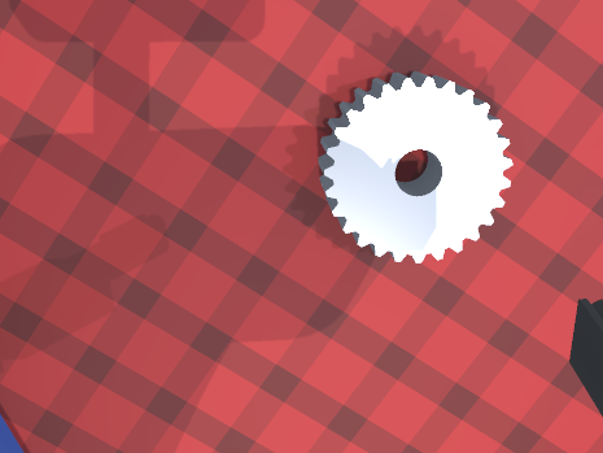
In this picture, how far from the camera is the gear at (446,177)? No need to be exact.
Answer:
The depth is 9 in.
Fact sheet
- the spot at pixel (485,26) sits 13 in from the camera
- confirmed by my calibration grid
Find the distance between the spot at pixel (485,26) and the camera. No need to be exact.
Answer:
From what you told me, 13 in.
